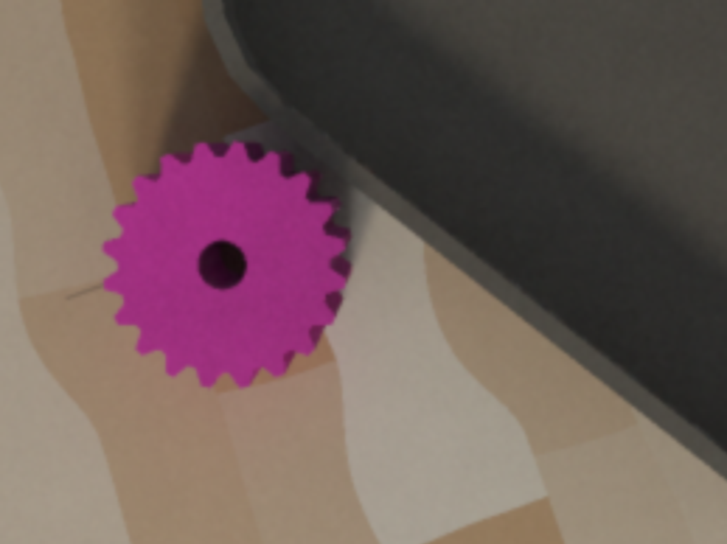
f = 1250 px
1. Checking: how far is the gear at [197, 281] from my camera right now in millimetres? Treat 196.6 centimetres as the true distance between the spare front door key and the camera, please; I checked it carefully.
190 millimeters.
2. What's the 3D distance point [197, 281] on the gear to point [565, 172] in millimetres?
62 millimeters.
